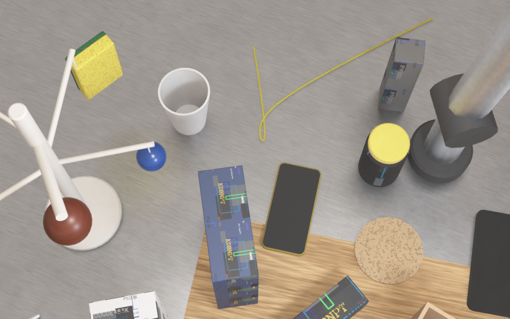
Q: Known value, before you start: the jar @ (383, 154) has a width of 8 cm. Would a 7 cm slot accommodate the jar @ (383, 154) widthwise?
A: no
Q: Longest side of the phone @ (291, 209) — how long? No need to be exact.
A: 18 cm
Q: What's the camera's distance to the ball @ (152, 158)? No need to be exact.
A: 145 cm
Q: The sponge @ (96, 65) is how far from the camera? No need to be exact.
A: 152 cm
